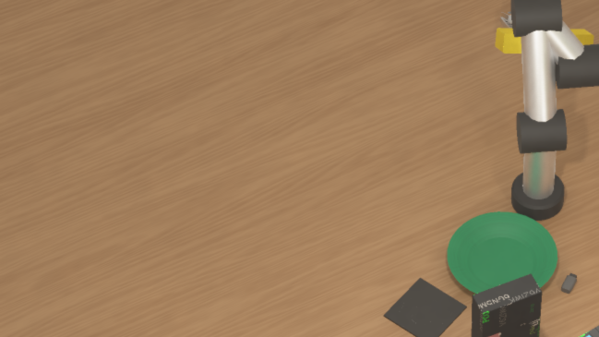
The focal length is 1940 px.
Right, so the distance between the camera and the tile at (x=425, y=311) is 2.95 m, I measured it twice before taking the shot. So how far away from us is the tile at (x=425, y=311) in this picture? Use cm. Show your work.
Distance from the camera ≈ 295.0 cm (from the question)
There's nothing to calculate: the depth is 295.0 cm.
